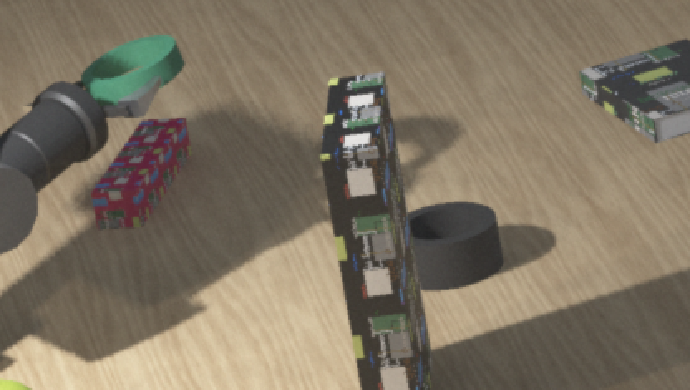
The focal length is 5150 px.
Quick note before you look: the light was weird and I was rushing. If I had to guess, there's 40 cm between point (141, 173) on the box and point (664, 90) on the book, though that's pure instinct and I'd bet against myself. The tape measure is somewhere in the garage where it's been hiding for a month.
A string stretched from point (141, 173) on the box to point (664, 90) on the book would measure 54 cm.
